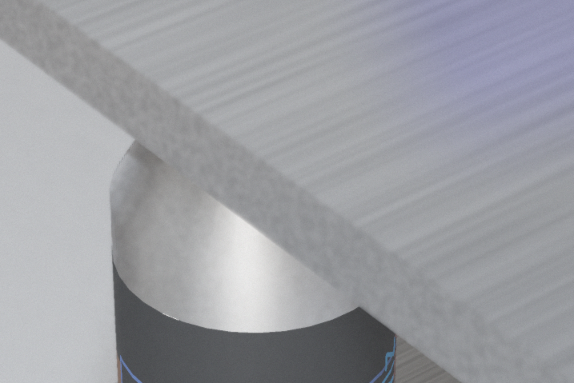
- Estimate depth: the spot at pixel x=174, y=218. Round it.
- Approx. 20 in
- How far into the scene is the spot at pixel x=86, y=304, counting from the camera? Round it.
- Approx. 42 in
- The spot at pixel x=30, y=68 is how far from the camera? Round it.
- Approx. 48 in
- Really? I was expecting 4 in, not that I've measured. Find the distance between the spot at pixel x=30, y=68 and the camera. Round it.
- Approx. 48 in
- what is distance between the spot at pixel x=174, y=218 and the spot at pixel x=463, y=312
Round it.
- Approx. 9 in
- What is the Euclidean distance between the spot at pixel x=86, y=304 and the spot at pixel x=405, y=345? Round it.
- Approx. 17 in
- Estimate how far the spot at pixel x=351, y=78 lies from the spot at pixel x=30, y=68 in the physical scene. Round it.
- Approx. 36 in
